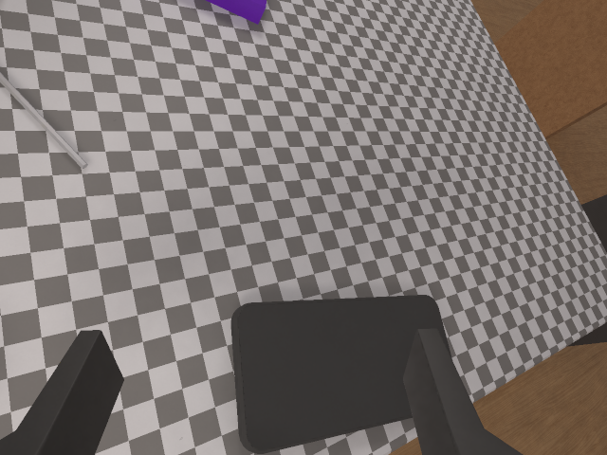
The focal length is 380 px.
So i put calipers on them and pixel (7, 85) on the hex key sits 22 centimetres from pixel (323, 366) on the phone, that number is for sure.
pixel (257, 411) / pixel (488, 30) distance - 248 centimetres
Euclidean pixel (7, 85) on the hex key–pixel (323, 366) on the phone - 22 centimetres
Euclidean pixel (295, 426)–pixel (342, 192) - 15 centimetres
